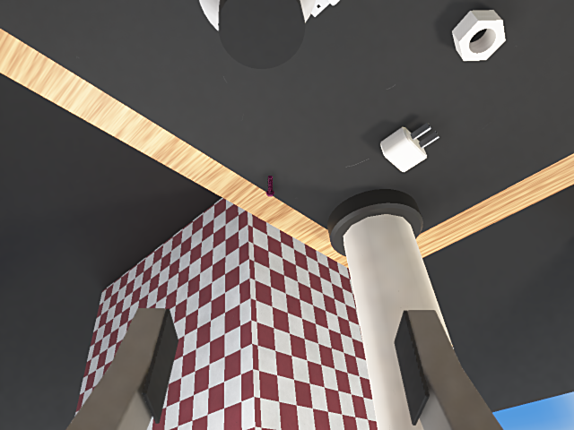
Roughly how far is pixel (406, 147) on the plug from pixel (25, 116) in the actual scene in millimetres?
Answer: About 1033 mm.
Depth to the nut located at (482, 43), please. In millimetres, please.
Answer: About 264 mm.
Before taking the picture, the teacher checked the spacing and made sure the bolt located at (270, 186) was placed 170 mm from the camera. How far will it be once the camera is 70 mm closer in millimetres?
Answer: 100 mm.
